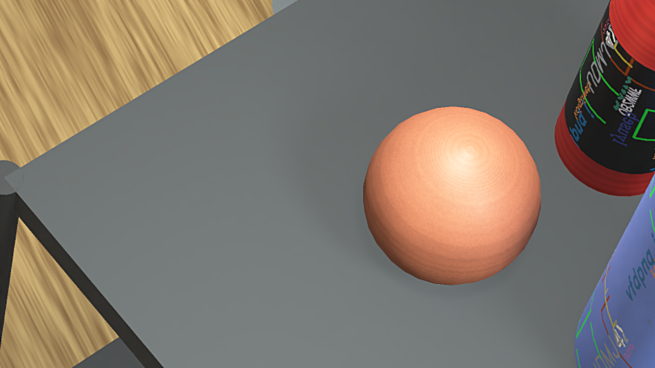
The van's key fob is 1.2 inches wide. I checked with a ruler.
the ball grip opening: 2.2 inches
